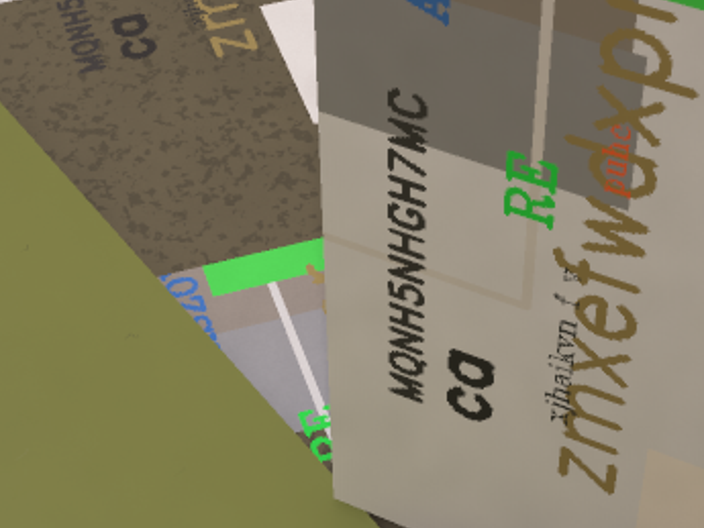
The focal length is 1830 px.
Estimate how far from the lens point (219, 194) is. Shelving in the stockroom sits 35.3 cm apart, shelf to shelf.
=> 45 cm
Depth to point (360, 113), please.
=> 30 cm
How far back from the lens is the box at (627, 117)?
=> 27.4 cm
